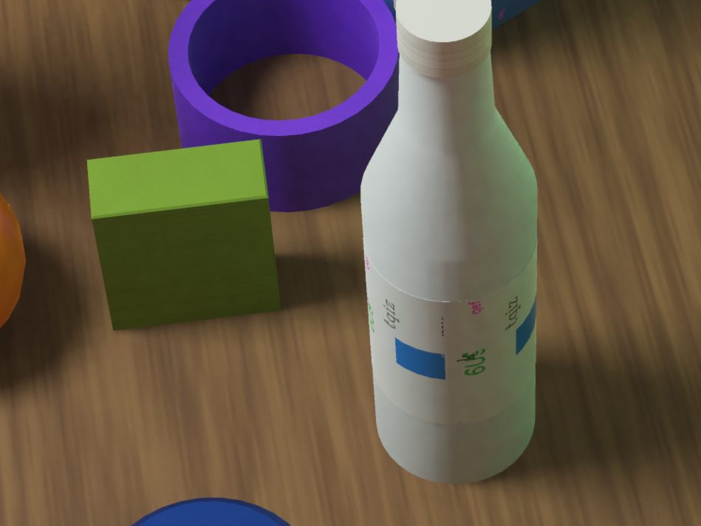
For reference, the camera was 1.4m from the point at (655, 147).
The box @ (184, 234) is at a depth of 1.29m.
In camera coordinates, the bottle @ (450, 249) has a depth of 1.15m.
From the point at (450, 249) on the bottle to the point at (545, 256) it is 0.22m.
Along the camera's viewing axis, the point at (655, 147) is 1.4m out.
